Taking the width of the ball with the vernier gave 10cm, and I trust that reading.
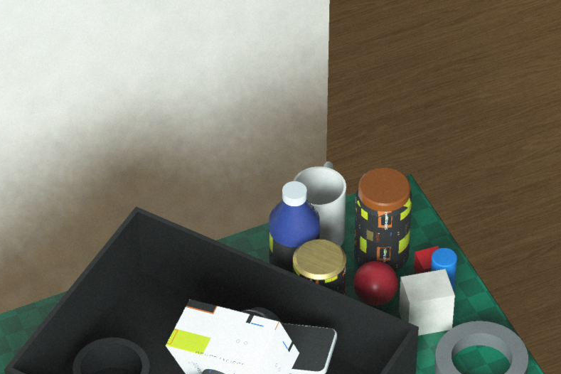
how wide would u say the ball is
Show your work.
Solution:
Physical size: about 10.0 cm, as given
So the width is 10.0 cm.
